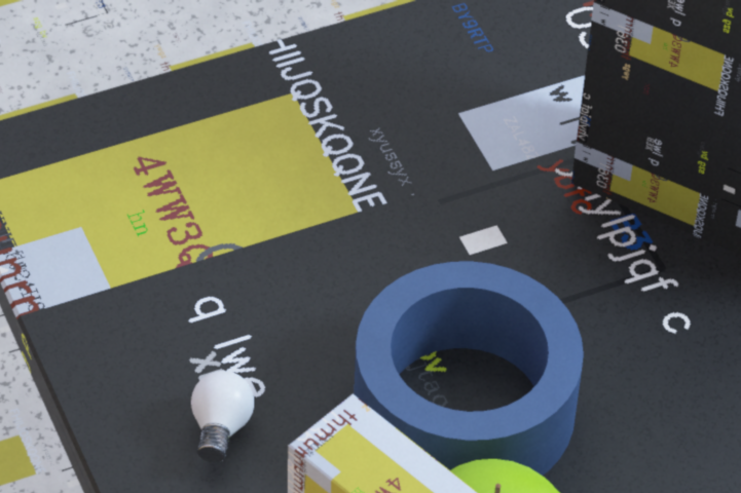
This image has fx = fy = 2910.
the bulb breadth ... 3 cm
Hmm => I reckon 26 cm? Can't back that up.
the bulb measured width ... 3 cm
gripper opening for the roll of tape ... 11 cm
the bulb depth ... 140 cm
